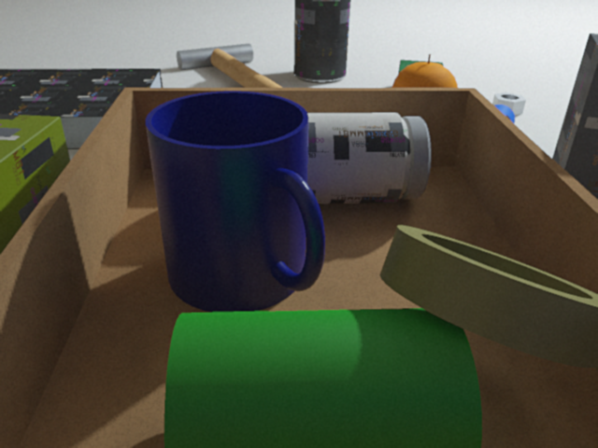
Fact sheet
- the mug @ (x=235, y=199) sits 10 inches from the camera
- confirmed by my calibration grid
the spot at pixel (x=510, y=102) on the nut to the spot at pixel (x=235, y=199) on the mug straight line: 17 inches.
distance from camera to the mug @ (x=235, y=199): 10 inches.
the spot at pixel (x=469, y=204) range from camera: 16 inches.
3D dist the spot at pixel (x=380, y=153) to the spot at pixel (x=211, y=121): 5 inches.
